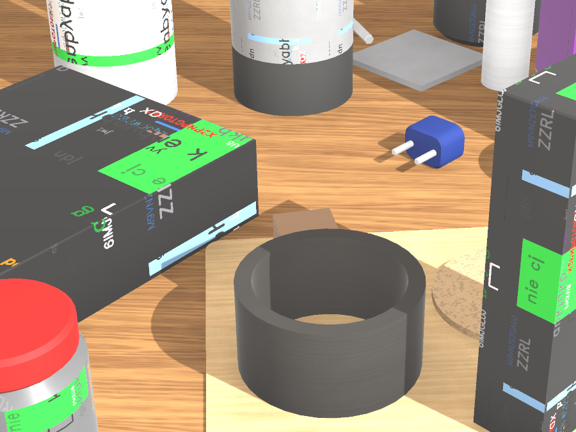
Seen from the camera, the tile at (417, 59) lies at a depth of 916 millimeters.
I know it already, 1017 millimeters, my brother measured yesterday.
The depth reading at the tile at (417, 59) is 1017 millimeters.
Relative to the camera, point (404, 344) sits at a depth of 619 millimeters.
